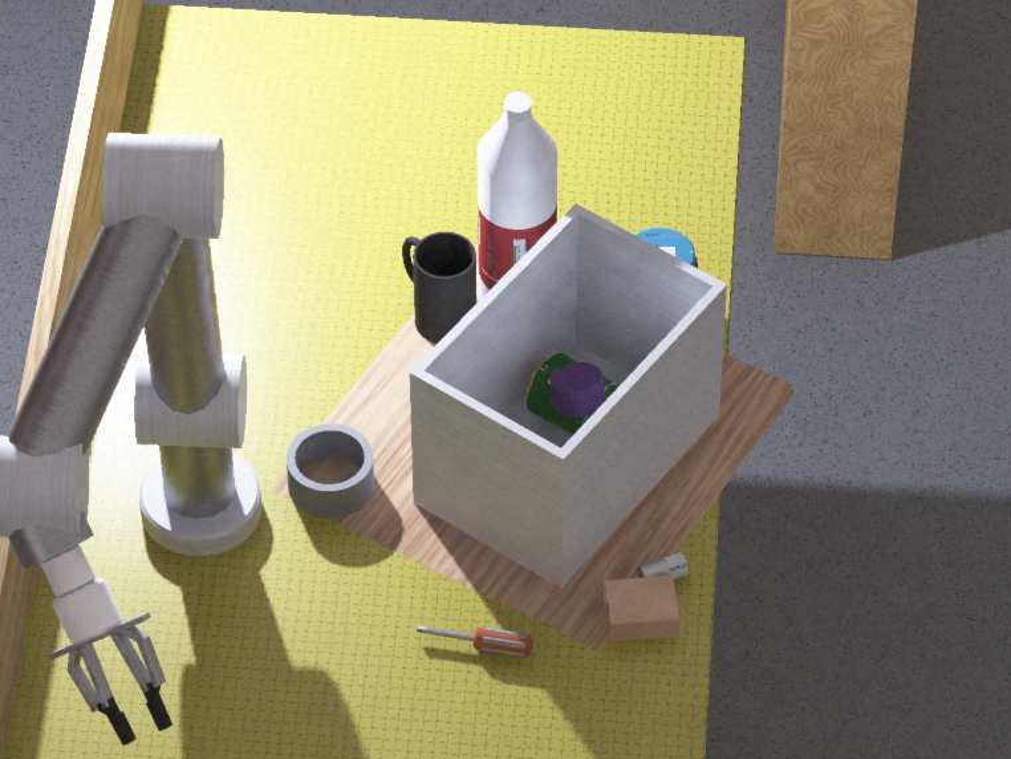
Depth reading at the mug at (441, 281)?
15.3 feet

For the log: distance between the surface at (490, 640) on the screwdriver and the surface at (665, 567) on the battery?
0.7 feet

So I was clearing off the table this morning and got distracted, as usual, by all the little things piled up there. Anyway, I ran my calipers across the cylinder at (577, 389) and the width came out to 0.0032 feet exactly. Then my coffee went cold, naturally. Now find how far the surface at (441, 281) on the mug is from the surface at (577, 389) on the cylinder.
0.7 feet

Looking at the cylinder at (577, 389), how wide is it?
0.0032 feet can't be right. It looks like about 0.2 feet.

